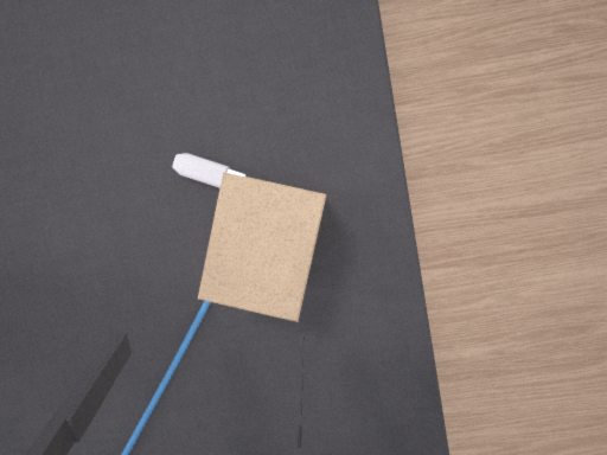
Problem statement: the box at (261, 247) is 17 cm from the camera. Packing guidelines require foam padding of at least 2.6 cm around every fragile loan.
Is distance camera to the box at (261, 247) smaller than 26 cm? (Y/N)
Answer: Y
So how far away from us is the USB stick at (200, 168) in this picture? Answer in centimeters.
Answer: approx. 24 cm
